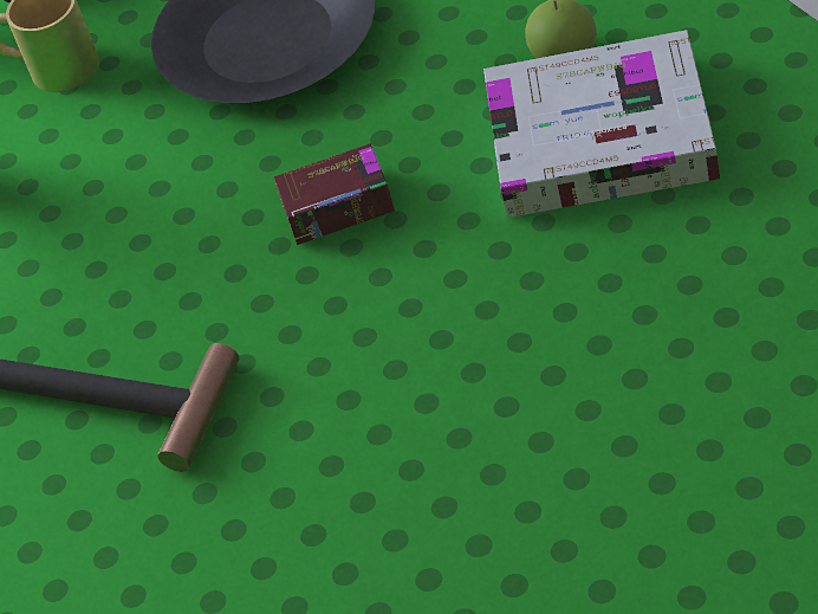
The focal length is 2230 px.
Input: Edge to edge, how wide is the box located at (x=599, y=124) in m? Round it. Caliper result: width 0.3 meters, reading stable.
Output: 0.3 meters wide.
